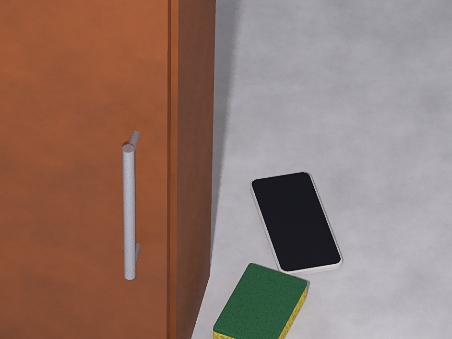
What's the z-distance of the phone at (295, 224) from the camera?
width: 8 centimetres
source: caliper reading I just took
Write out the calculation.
Real size = 8.0 cm (from the question)
Opposite edges: (265, 234), (325, 213)
Apparent size = √((325 − 265)² + (234 − 213)²) = 64 px
Focal length ≈ 2530 px
Distance = focal length × real size / apparent size = 2530 × 8.0 / 64 = 316.2 cm
